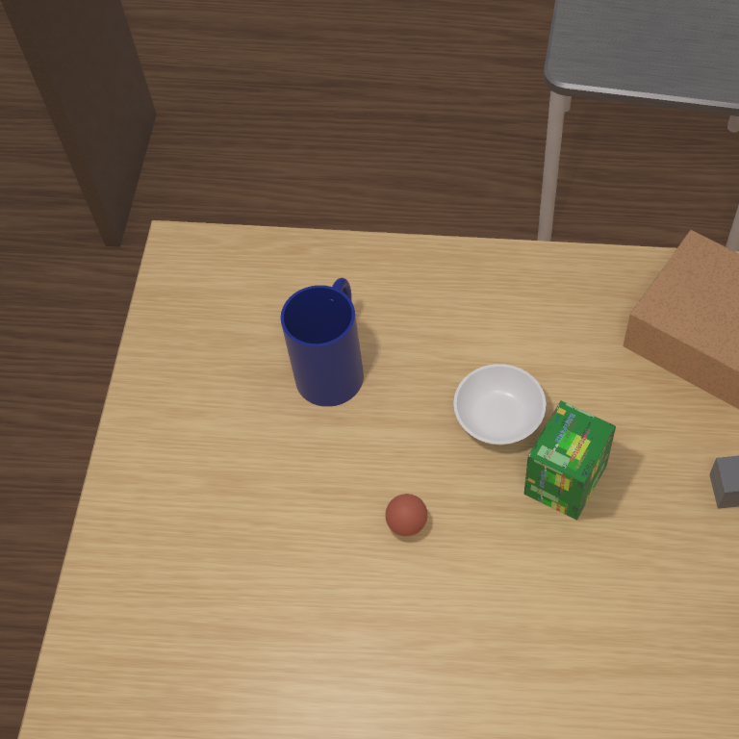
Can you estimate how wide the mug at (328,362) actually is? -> around 2.6 inches
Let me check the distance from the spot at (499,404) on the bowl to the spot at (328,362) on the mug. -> around 7.2 inches
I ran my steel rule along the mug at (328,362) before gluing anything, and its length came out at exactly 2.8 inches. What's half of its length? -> 1.4 inches
